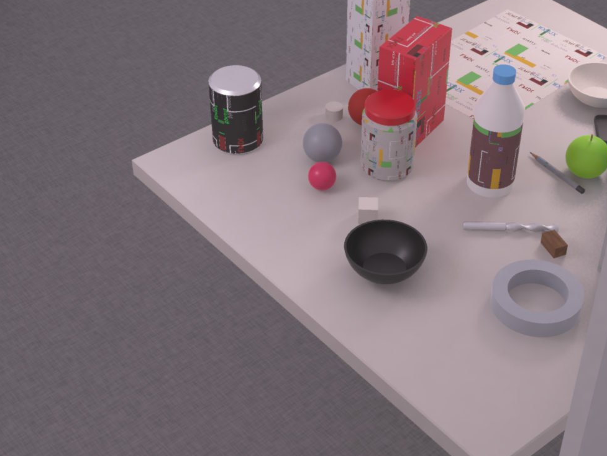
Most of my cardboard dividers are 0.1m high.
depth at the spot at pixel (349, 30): 1.7m.
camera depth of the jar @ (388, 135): 1.5m.
